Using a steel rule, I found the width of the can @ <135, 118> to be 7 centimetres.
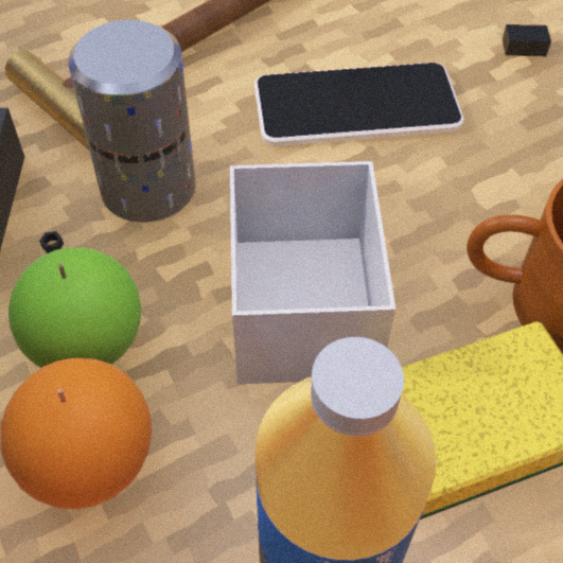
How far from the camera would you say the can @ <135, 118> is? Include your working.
Actual size = 7.0 cm (from the question)
Edge pixels: (86, 133), (187, 108)
Size in pixels = √((187 − 86)² + (133 − 108)²) = 104 px
Focal length ≈ 830 px
Depth = focal length × actual size / size in pixels = 830 × 7.0 / 104 = 55.9 cm
